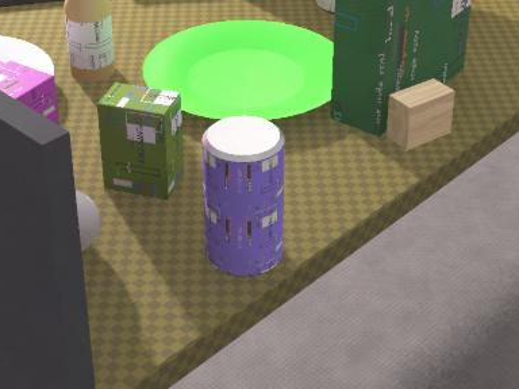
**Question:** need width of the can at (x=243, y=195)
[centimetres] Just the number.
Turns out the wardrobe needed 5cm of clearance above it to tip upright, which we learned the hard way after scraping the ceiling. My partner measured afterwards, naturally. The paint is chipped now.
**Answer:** 6.3

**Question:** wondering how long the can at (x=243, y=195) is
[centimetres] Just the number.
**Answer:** 13.2

